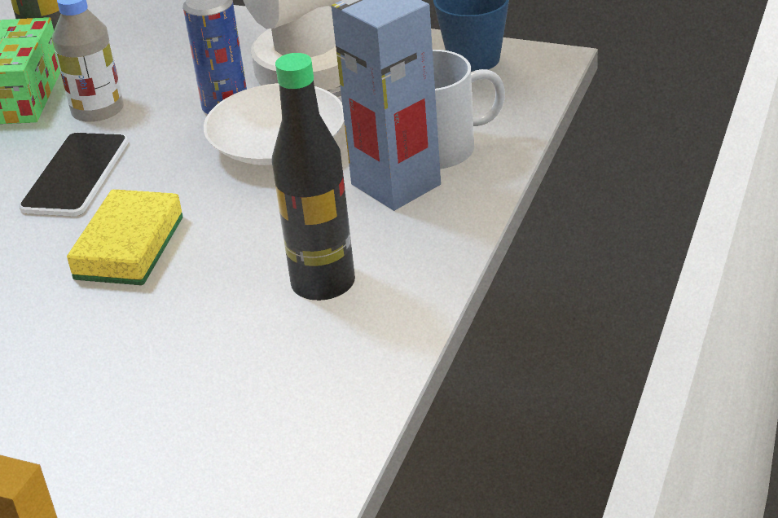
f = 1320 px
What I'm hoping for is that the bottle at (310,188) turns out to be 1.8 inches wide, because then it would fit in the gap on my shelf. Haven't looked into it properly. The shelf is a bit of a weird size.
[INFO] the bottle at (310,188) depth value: 44.4 inches.
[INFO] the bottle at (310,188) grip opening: 2.3 inches.
